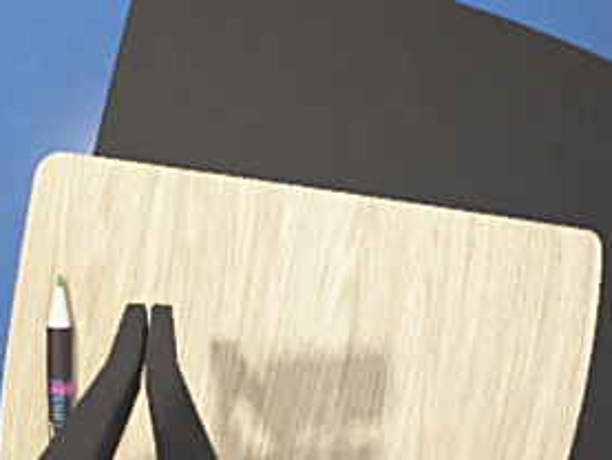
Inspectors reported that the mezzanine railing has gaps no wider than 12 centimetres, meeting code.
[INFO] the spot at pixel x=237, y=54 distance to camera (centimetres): 28
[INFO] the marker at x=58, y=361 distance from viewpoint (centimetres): 23
